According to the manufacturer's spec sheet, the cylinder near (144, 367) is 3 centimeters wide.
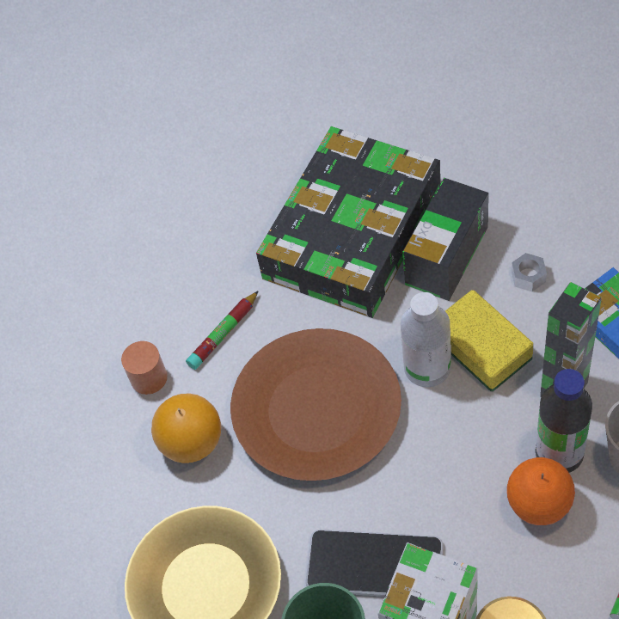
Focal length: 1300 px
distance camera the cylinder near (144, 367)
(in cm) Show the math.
Actual size ≈ 3.0 cm (as stated)
Edge pixels: (127, 374), (162, 360)
Size in the image = √((162 - 127)² + (374 - 360)²) = 38 px
Depth = focal length × actual size / size in the image = 1300 × 3.0 / 38 = 102.6 cm
